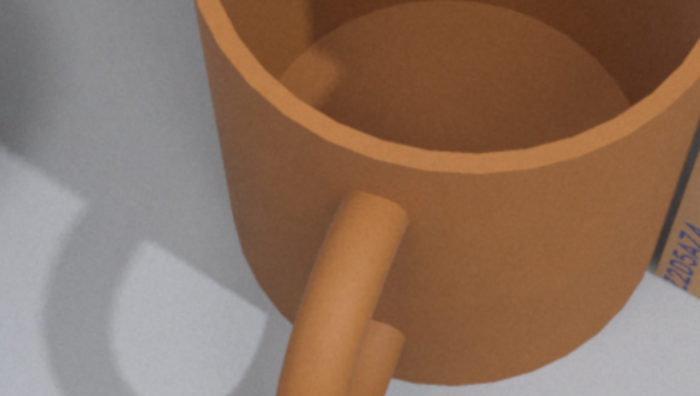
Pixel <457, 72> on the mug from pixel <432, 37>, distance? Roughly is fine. 1 cm
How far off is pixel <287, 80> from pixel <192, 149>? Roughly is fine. 2 cm
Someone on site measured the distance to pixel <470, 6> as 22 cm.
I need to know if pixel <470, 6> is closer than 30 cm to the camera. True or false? true
